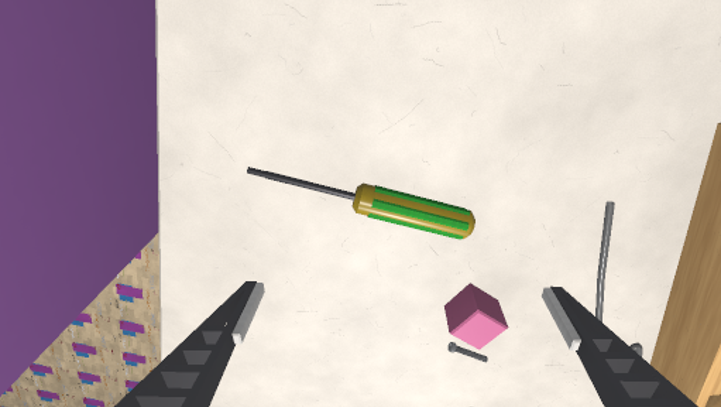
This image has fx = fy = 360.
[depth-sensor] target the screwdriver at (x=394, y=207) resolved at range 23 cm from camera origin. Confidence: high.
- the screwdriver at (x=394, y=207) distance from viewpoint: 23 cm
